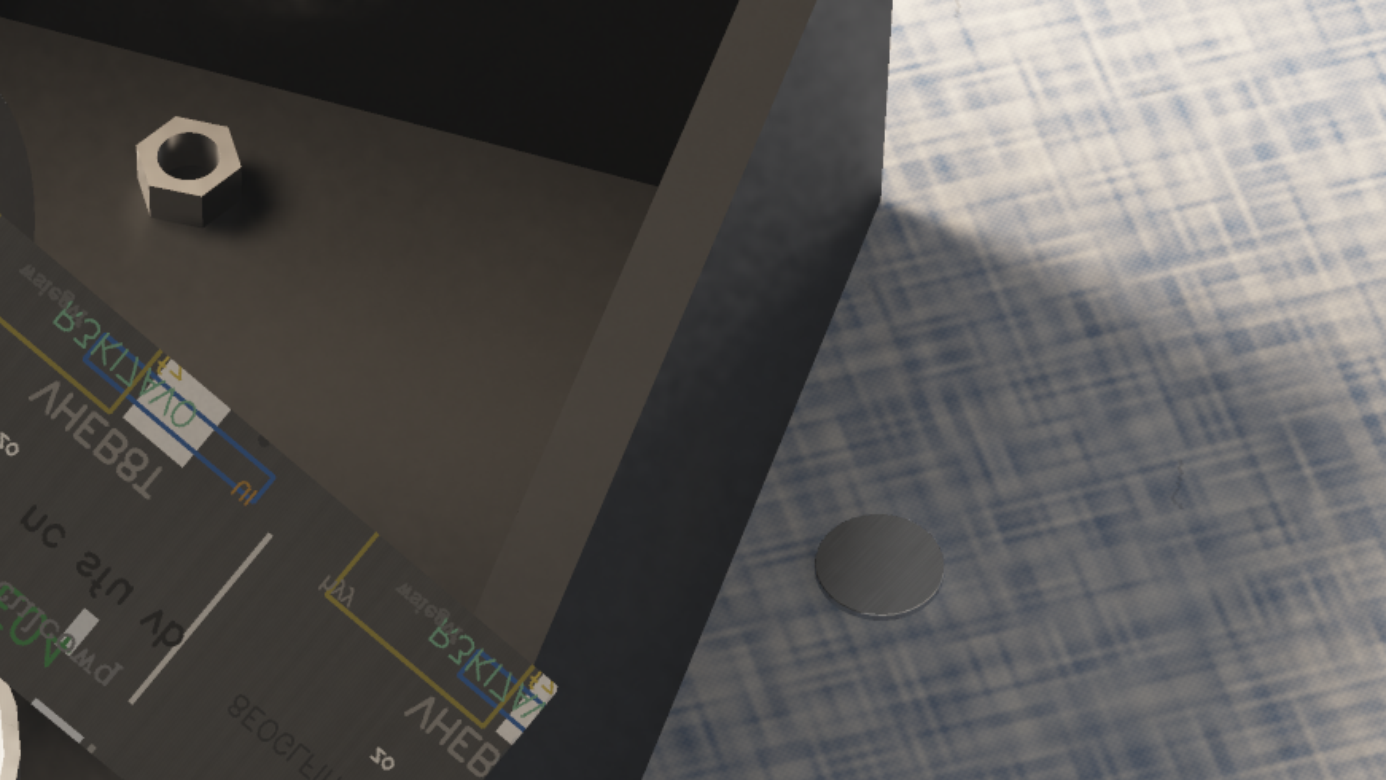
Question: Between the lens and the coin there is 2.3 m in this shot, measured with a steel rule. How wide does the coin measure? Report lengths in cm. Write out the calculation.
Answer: Distance: about 230.0 cm (from the question)
Endpoints: (815, 567), (944, 567)
Apparent size = 944 - 815 = 129 px
Focal length: about 8640 px
True size = distance * apparent size / focal length = 230.0 * 129 / 8640 = 3.4 cm
